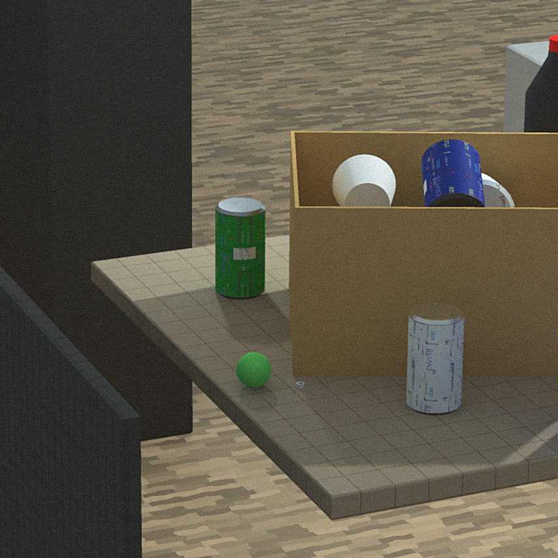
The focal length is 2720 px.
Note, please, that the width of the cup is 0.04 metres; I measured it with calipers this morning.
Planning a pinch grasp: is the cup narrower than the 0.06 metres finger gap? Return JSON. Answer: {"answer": true}
